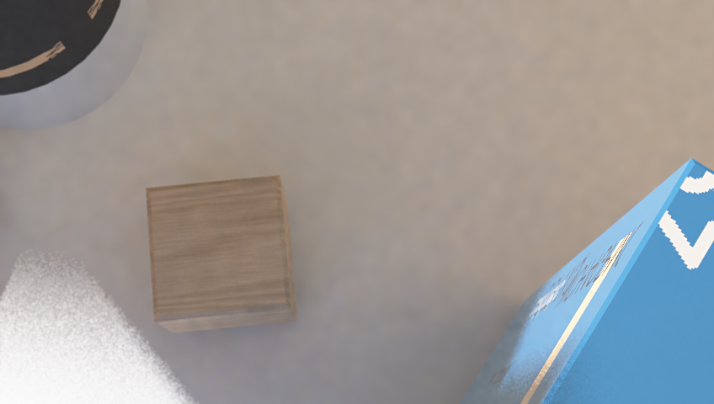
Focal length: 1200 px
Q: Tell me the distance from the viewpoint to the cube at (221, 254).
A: Around 34.7 cm.
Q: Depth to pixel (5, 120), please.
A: Around 38.5 cm.
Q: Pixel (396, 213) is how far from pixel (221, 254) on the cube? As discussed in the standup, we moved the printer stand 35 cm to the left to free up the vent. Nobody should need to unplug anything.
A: Around 6.8 cm.
